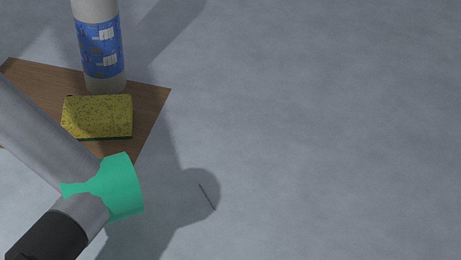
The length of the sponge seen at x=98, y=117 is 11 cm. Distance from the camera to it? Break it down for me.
True size ~ 11.0 cm (from the question)
Edges: (61, 119), (132, 116)
Apparent size = sqrt((132 - 61)**2 + (119 - 116)**2) = 71 px
Focal length ~ 480 px
Depth = focal length * true size / apparent size = 480 * 11.0 / 71 = 74.4 cm
